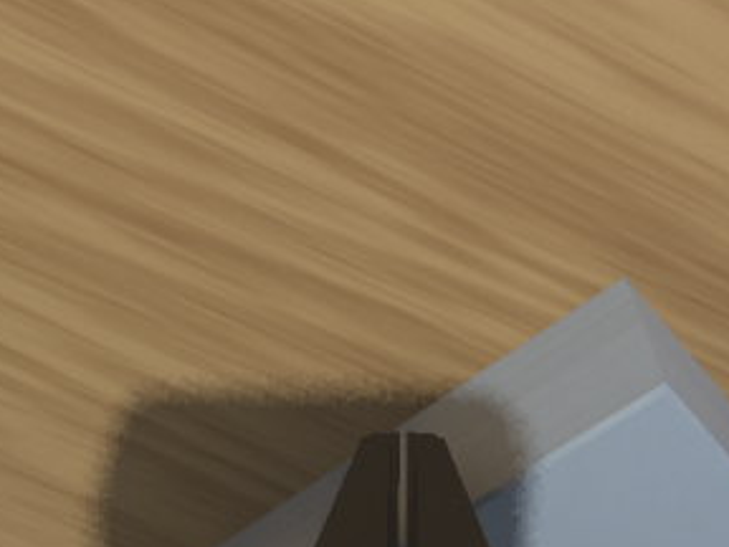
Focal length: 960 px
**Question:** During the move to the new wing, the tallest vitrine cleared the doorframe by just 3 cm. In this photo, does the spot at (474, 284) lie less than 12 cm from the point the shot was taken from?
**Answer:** nope

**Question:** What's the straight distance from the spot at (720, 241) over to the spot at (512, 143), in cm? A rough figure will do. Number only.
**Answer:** 3

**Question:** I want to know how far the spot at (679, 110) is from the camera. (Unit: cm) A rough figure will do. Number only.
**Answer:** 13

